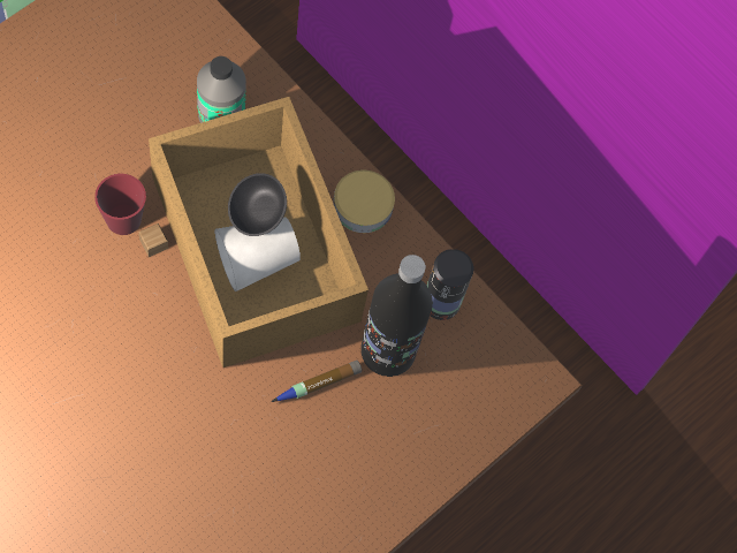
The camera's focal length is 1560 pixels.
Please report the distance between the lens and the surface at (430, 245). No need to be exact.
2.2 metres
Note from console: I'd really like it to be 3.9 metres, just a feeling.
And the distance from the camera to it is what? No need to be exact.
2.2 metres
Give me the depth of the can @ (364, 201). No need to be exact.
2.2 metres
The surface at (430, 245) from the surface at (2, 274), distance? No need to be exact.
0.6 metres
